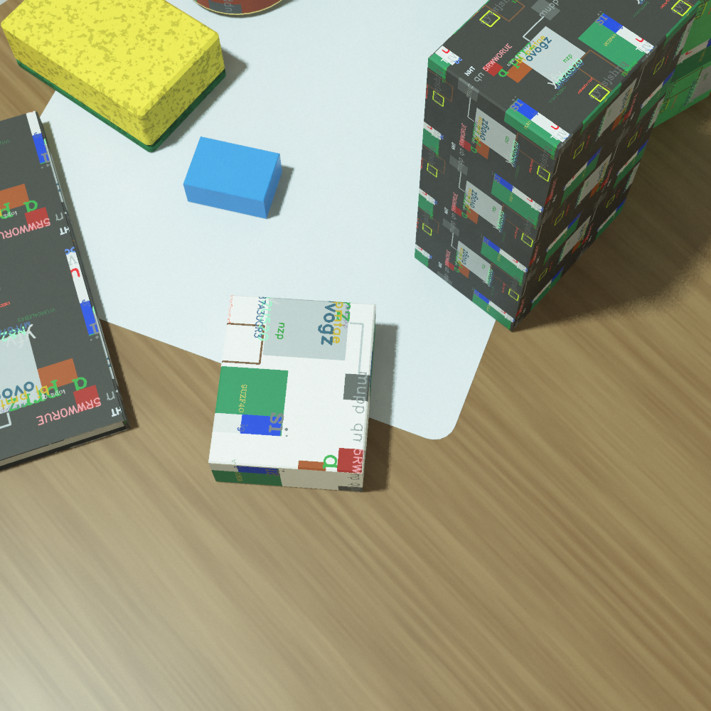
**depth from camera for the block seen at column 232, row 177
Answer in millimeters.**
627 mm

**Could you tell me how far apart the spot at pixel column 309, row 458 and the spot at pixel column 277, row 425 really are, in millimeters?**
22 mm

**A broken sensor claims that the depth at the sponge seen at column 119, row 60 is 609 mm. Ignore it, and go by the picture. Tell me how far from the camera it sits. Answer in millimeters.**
636 mm

